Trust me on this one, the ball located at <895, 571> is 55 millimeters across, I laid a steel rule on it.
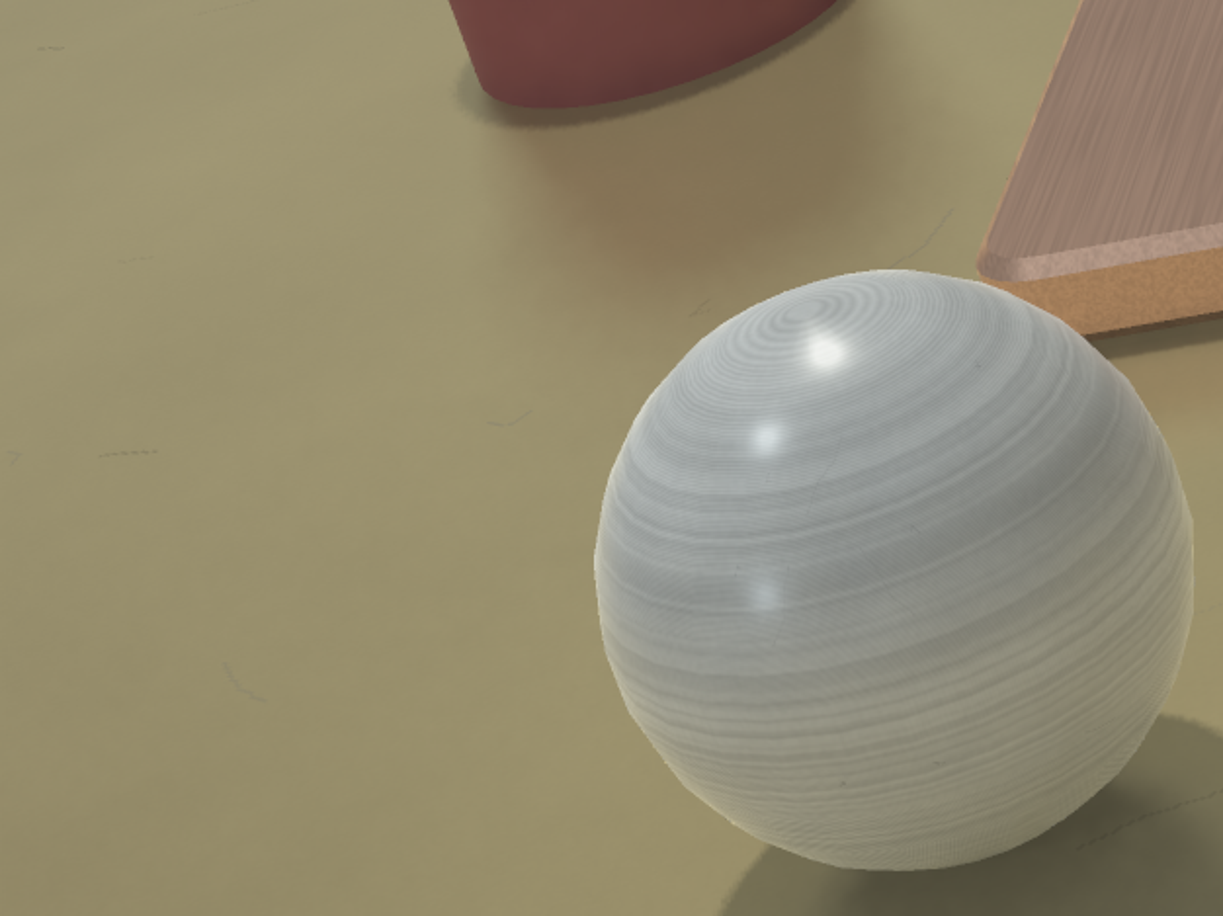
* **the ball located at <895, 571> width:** 55 millimeters.
